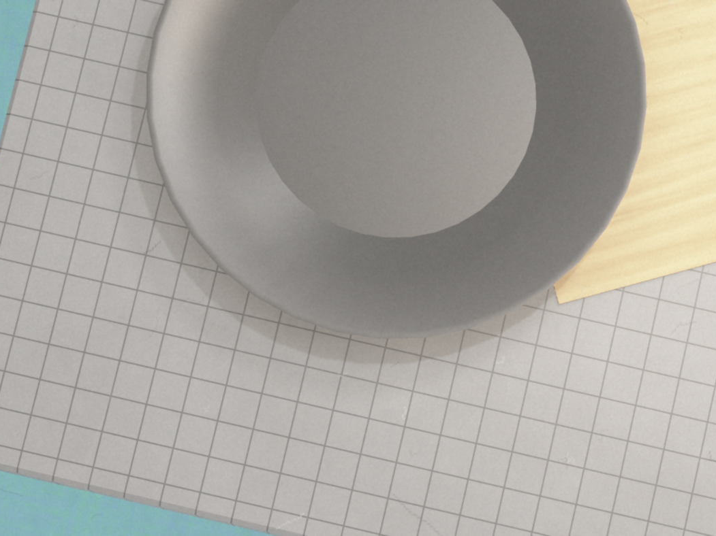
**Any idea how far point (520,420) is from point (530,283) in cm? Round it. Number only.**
6

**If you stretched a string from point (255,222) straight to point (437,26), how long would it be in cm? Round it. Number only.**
11

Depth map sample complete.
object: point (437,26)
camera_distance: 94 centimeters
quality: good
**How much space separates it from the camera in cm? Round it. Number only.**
94

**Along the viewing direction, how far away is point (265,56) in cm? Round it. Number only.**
94

